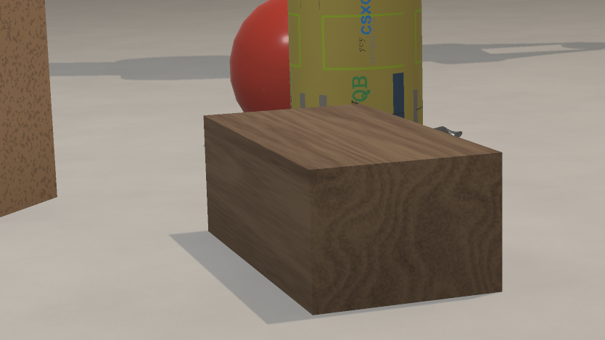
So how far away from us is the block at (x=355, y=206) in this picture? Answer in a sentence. Seen from the camera, the block at (x=355, y=206) lies at a depth of 394 mm.
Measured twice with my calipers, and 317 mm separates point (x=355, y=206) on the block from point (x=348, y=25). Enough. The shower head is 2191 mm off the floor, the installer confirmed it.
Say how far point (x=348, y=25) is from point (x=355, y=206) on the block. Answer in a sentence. Taking depth into account, point (x=355, y=206) on the block and point (x=348, y=25) are 317 mm apart.
